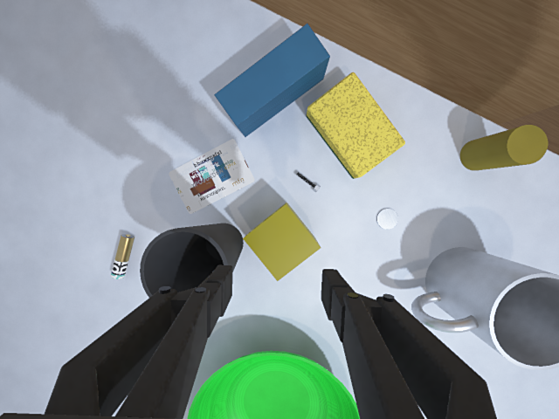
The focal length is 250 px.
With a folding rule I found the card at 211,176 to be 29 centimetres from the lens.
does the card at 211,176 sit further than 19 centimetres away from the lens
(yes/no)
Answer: Yes.
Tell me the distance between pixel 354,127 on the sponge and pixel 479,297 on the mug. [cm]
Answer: 18 centimetres.
